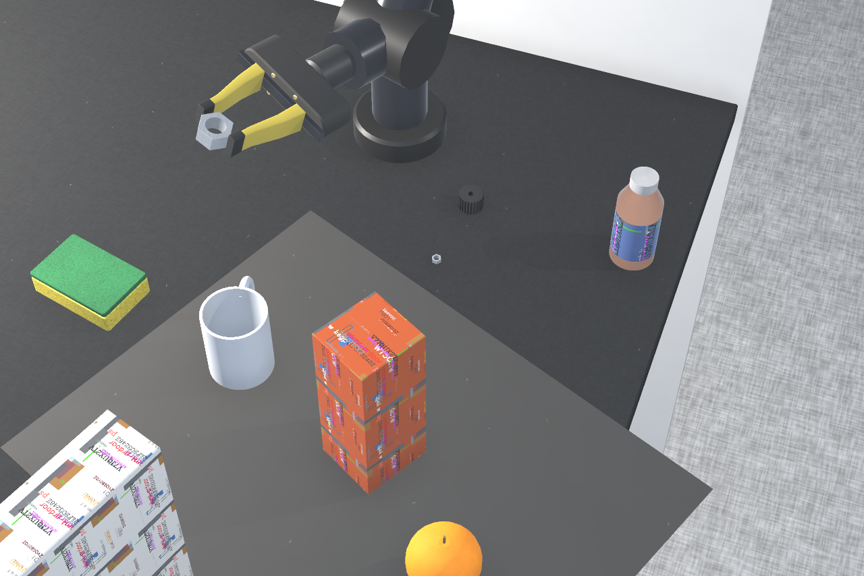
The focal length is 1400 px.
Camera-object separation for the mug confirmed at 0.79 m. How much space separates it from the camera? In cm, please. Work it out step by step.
Depth = 79.0 cm, as given
So the depth is 79.0 cm.
